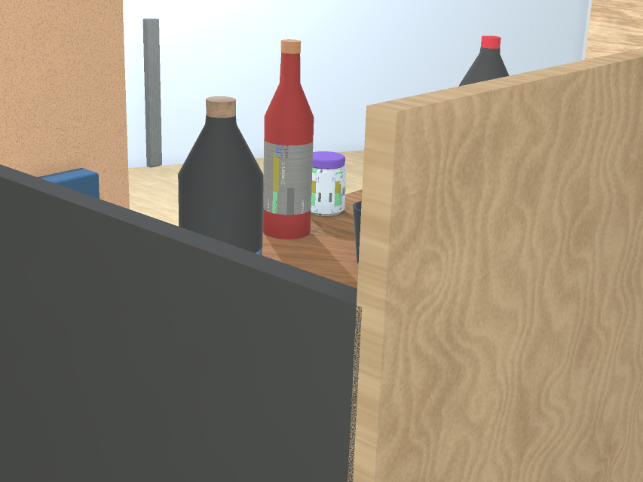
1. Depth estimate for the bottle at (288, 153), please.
147 cm
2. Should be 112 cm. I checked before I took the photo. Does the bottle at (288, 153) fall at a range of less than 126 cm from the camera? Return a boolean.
true
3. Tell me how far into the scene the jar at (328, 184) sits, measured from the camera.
123 cm
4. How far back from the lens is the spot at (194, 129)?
325 cm
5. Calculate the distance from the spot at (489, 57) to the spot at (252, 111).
222 cm
